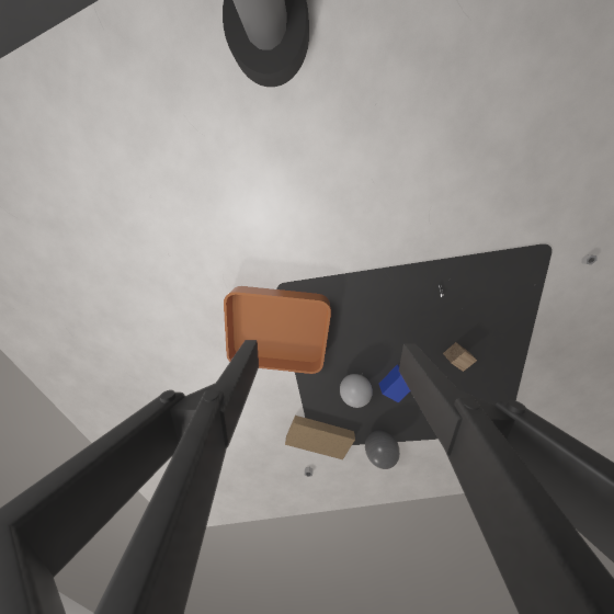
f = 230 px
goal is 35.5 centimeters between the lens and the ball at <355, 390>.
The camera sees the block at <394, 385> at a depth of 40.1 centimeters.
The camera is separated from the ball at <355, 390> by 38.1 centimeters.
